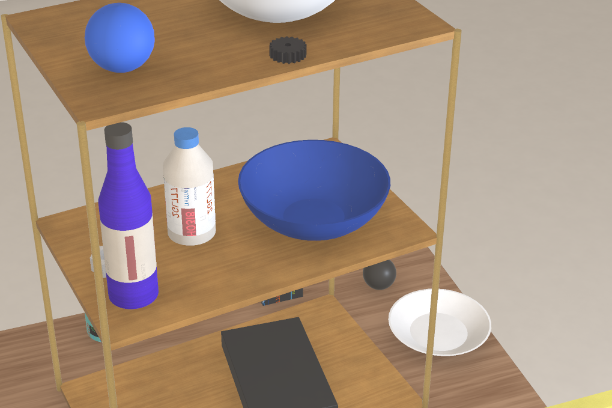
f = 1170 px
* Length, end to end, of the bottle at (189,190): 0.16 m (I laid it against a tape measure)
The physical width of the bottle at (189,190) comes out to 0.06 m.
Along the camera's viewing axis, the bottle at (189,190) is 1.48 m out.
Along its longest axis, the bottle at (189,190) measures 0.16 m.
